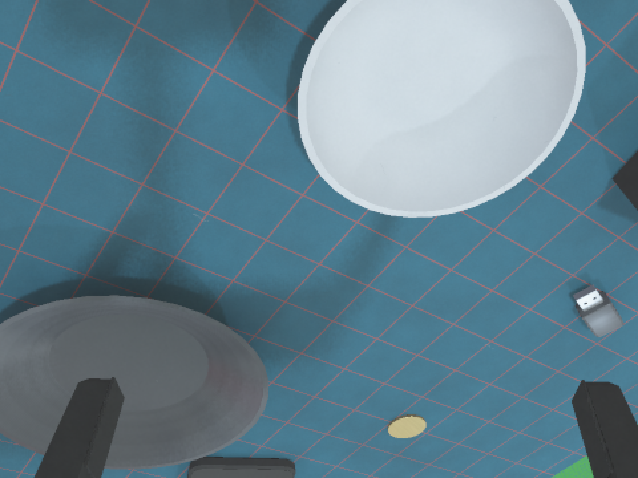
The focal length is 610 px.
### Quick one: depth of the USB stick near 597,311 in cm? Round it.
33 cm

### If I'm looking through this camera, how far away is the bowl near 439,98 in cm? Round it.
24 cm

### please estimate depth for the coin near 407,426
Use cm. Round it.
40 cm

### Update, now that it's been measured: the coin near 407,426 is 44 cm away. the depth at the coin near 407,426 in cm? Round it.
44 cm

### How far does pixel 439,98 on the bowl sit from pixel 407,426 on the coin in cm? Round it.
26 cm

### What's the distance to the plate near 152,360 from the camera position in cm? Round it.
36 cm

